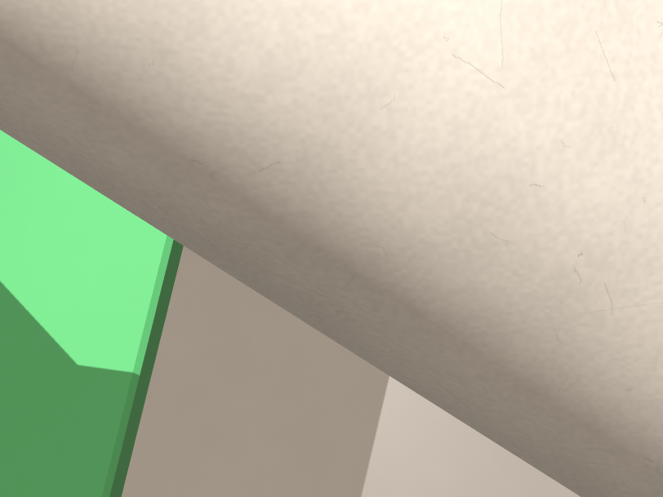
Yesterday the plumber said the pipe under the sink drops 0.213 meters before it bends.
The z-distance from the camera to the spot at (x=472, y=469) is 1.458 meters.
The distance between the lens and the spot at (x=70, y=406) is 0.592 meters.
